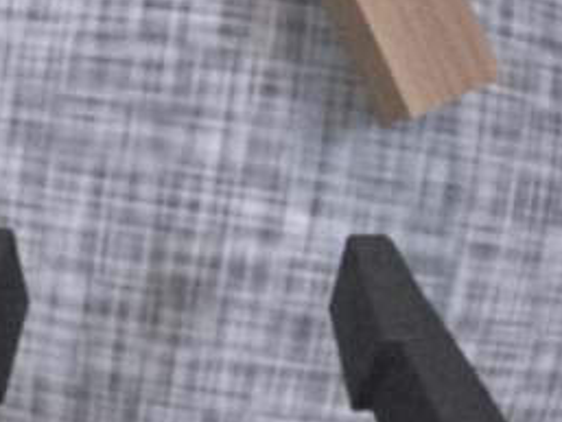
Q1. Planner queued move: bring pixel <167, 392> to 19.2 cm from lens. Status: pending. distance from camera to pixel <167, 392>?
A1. The camera is 20.4 cm from pixel <167, 392>.

